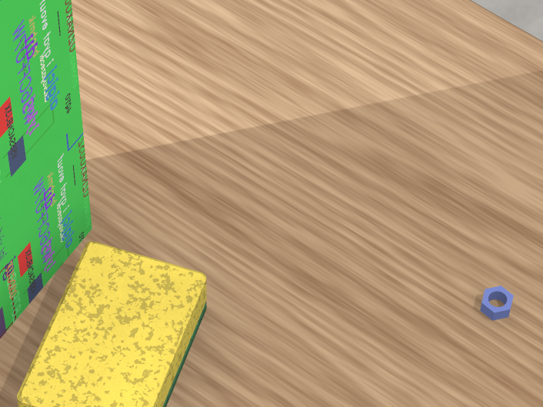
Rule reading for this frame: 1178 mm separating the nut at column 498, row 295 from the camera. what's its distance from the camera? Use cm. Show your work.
Depth = 117.8 cm (from the question)
So the depth is 117.8 cm.
